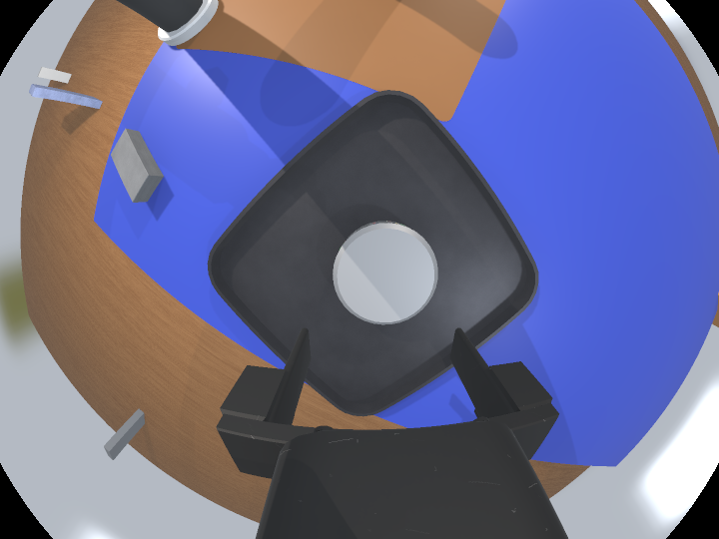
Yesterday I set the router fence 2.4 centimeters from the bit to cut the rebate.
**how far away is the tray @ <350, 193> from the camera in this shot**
21.6 centimeters.

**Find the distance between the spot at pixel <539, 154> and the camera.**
19.7 centimeters.

